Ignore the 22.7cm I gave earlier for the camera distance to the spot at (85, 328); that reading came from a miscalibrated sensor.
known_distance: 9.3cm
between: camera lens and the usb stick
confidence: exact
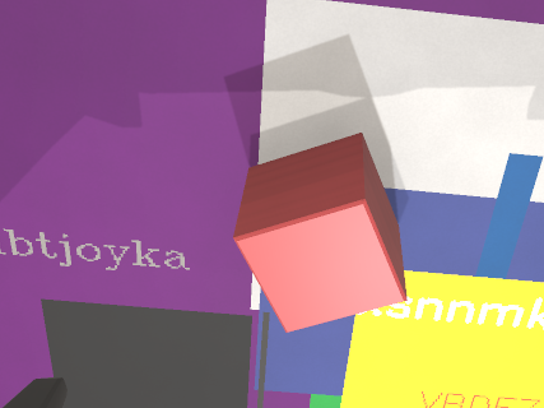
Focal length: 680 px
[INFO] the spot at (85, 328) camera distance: 26.1cm
